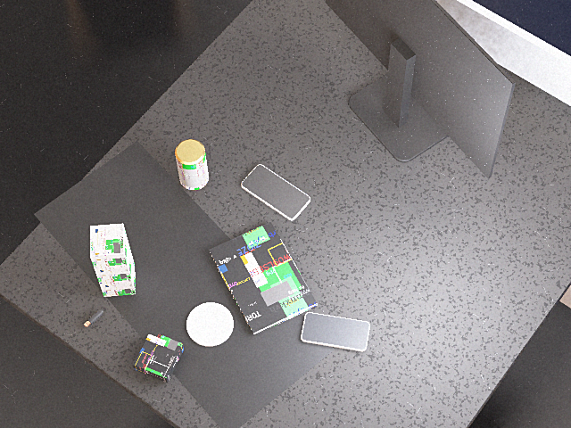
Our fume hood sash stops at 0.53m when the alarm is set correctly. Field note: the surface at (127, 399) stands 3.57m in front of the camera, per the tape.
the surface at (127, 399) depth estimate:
3.57m
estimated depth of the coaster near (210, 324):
2.69m
